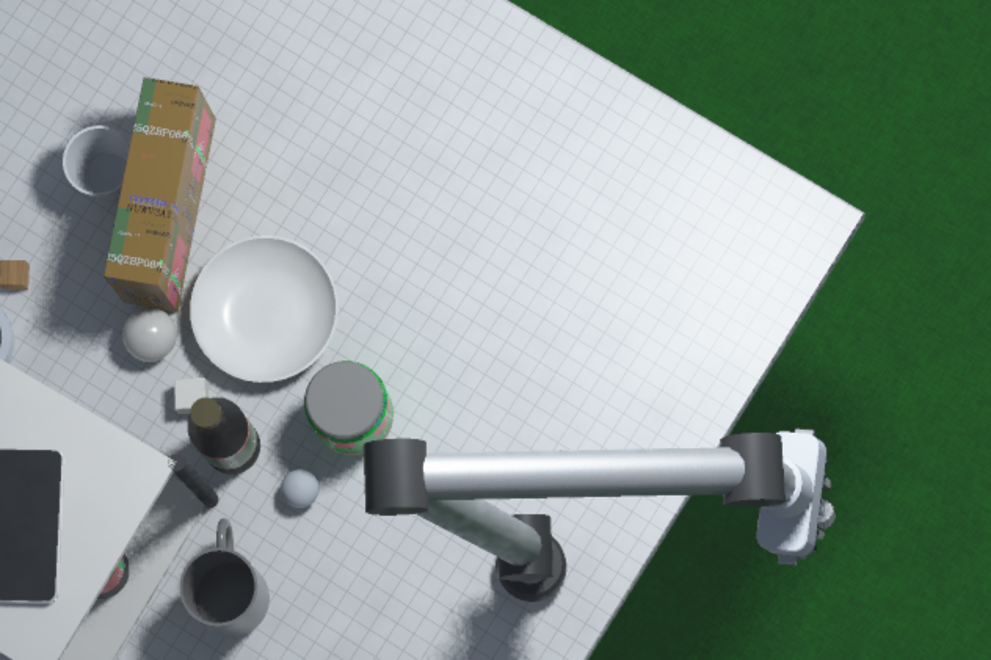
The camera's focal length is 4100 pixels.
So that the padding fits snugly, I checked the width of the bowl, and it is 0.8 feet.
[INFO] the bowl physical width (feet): 0.8
